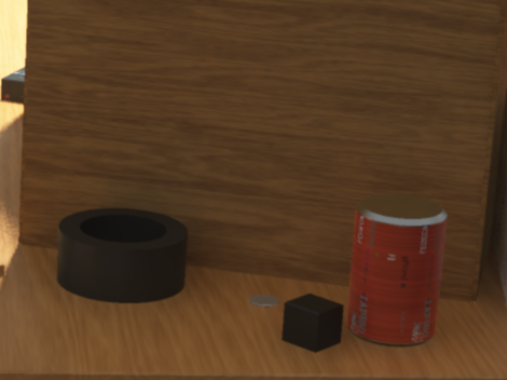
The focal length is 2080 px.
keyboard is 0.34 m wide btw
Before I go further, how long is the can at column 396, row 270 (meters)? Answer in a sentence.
I'd say 0.12 m.
